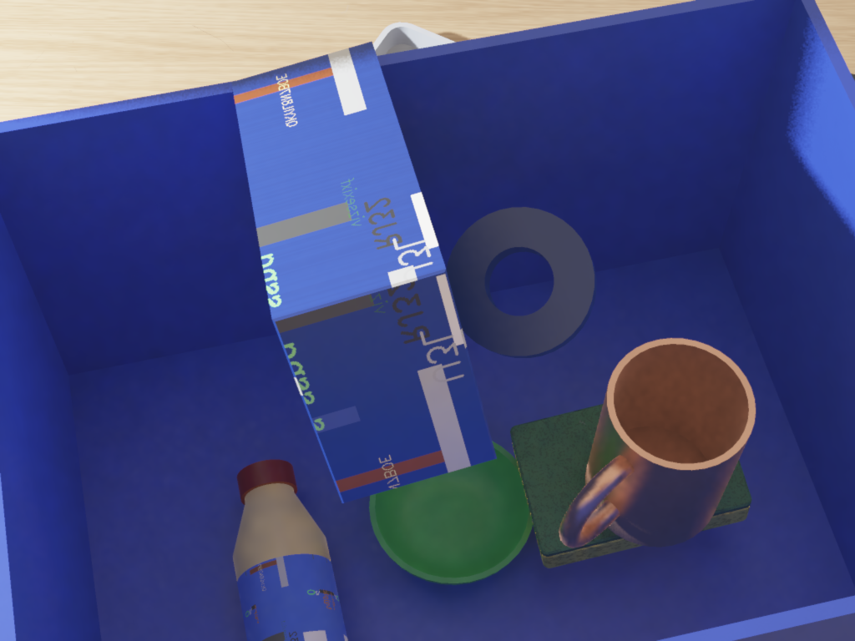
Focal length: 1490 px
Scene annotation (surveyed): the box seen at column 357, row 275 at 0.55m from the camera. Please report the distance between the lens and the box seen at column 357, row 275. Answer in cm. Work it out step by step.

Depth ≈ 55.0 cm (as stated)
So the depth is 55.0 cm.
